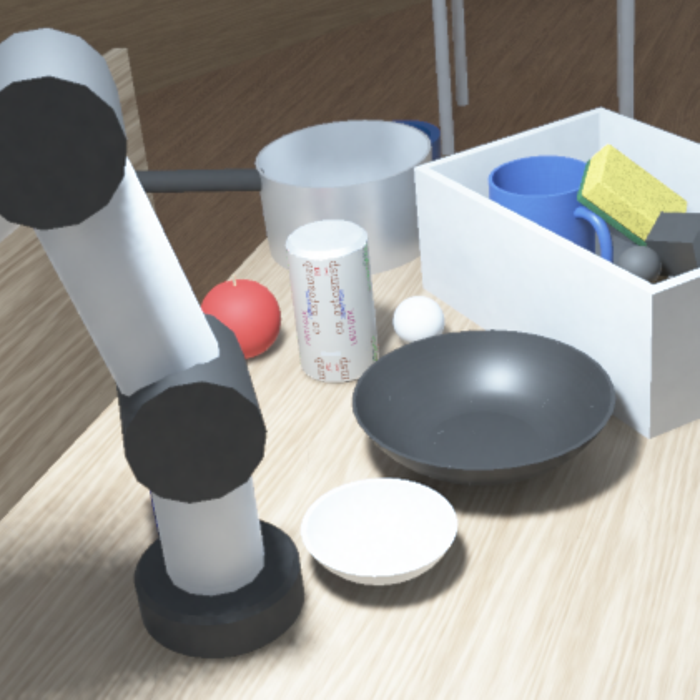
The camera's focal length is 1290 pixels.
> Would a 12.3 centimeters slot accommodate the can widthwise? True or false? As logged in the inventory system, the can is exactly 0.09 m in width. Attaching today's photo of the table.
True
